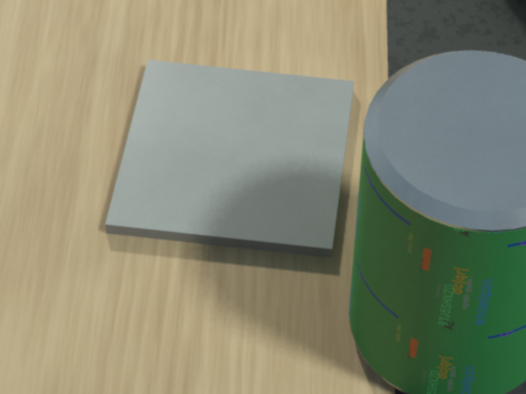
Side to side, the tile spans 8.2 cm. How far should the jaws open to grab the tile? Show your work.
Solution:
Actual span = 8.2 cm (your figure)
No estimate is needed, so the answer is 8.2 cm.
